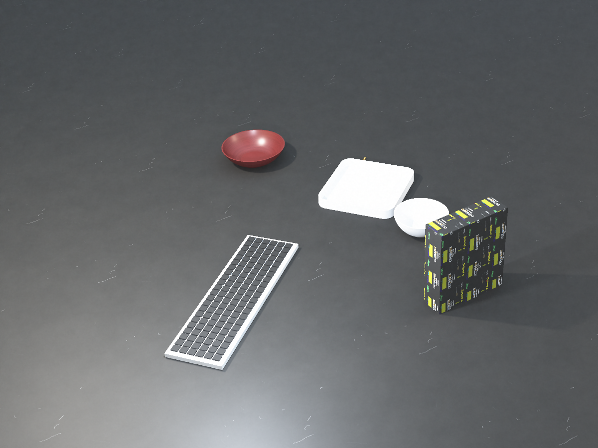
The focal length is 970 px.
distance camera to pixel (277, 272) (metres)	2.19
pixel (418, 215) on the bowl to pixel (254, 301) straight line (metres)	0.49
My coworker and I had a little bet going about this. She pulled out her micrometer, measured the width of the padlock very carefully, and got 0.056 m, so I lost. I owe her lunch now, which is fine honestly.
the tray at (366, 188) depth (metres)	2.47
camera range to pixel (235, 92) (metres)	2.96
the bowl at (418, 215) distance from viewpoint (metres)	2.34
